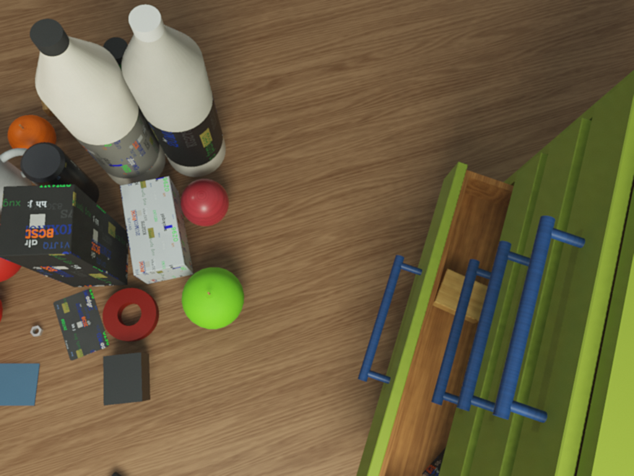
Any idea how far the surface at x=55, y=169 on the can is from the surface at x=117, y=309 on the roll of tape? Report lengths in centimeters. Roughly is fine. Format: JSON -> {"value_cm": 20}
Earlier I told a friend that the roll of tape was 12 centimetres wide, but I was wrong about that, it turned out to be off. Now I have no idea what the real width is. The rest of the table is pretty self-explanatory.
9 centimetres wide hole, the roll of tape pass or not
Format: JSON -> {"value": true}
